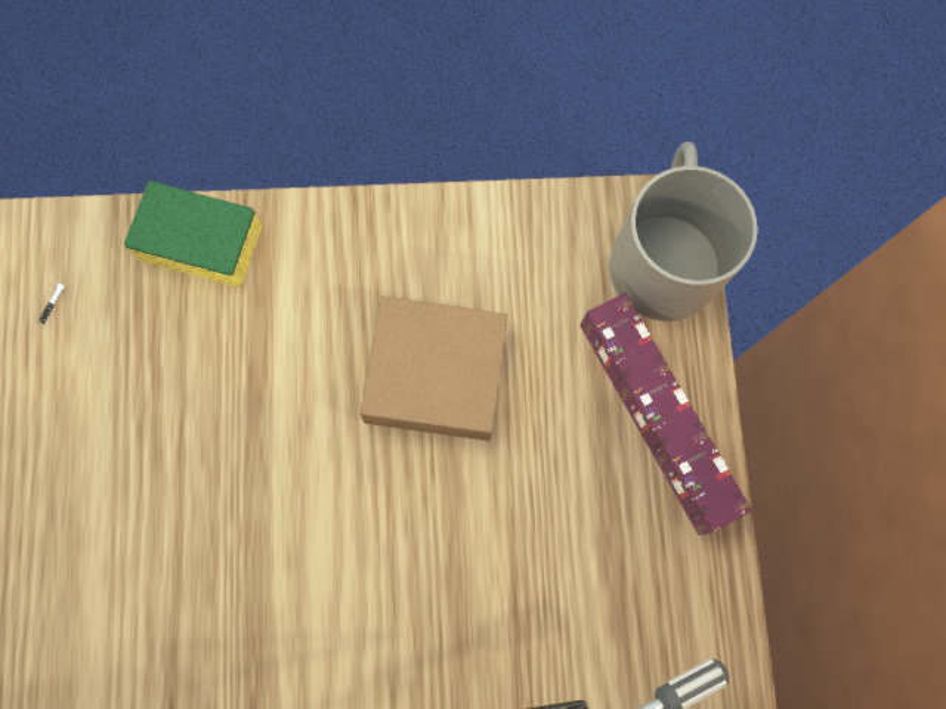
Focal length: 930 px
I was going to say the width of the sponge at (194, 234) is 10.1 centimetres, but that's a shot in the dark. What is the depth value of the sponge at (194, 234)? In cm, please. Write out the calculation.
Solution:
Physical size ≈ 6.2 cm
Edge pixels: (183, 271), (203, 195)
Size in the image = sqrt((203 - 183)^2 + (271 - 195)^2) = 79 px
Depth = focal length * physical size / size in the image = 930 * 6.2 / 79 = 73.0 cm
